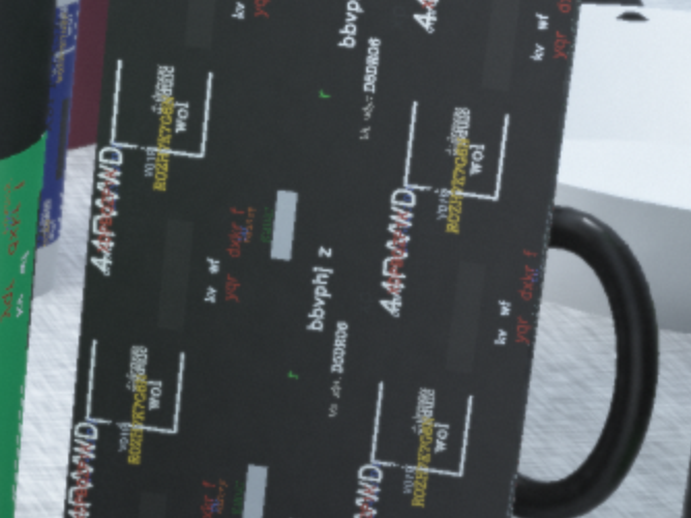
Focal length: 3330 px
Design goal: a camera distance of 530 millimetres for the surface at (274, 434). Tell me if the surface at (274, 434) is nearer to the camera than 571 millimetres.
no
